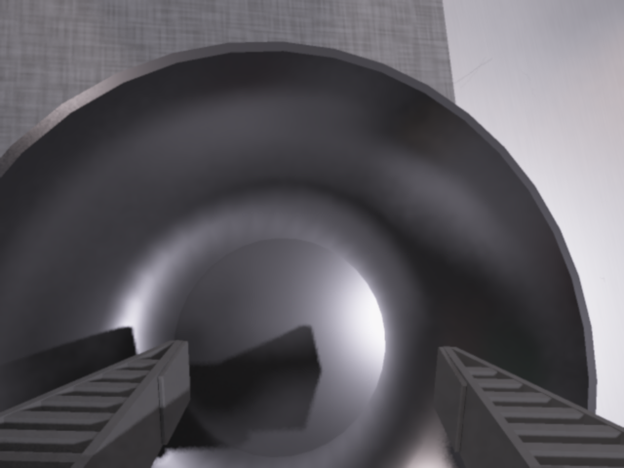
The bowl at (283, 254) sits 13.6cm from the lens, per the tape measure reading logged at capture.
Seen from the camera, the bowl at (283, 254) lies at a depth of 13.6cm.
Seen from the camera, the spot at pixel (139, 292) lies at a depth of 12.3cm.
